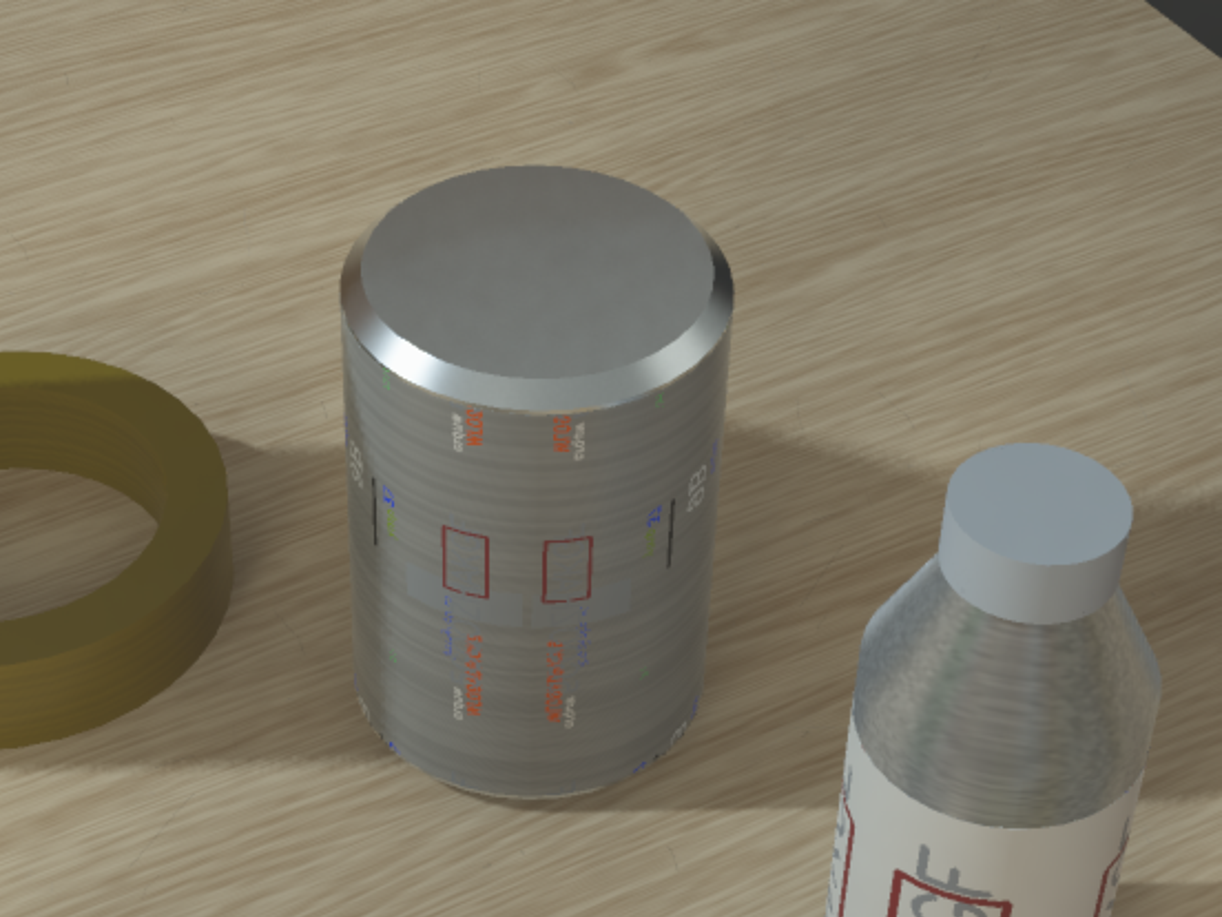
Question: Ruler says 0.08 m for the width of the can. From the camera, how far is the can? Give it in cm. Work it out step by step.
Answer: Physical size = 8.0 cm, as given
Edges: (348, 482), (718, 482)
Size in pixels = 718 - 348 = 370 px
Focal length ≈ 2870 px
Depth = focal length * physical size / size in pixels = 2870 * 8.0 / 370 = 62.1 cm
